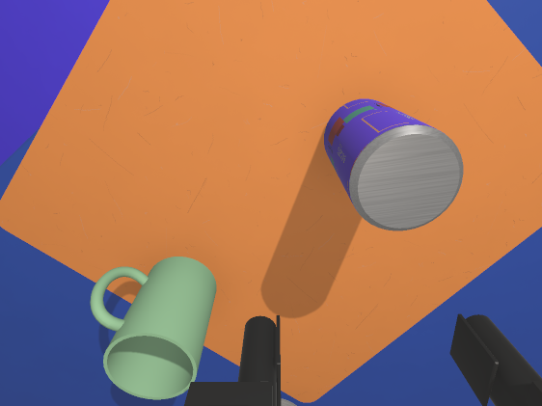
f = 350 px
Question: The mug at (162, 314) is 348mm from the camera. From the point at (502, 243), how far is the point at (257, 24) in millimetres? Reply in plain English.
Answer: 392mm

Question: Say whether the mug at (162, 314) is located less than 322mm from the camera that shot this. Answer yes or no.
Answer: No.

